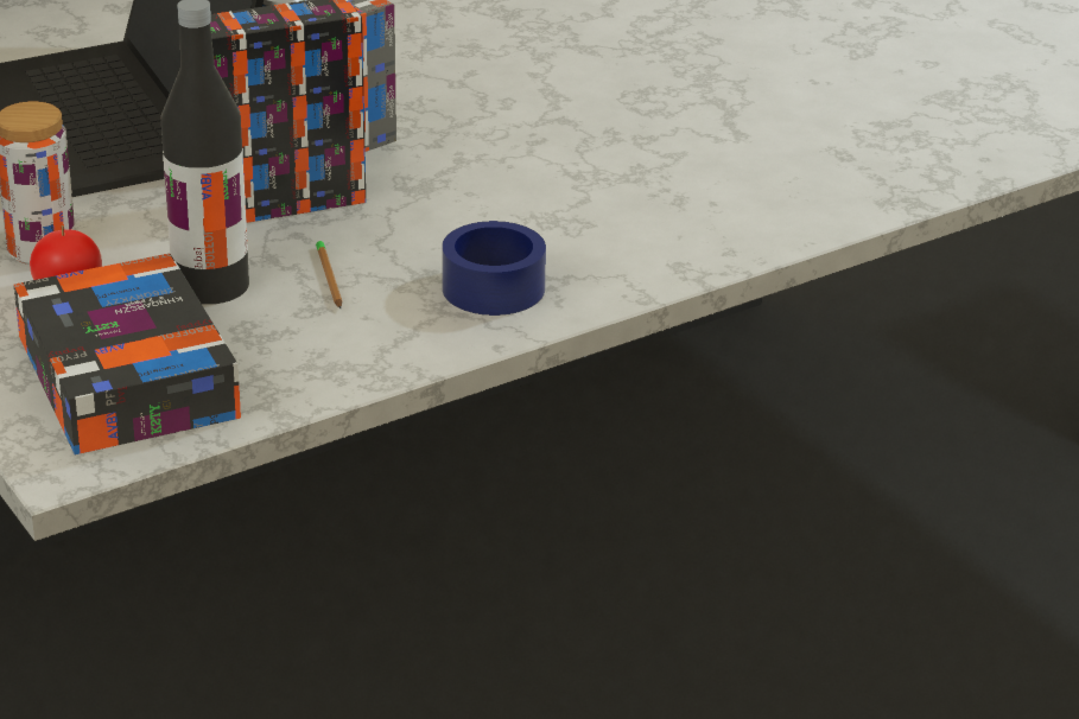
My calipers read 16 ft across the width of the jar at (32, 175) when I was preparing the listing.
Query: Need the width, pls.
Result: About 0.2 ft, going by the photo. Is 16 ft a typo?
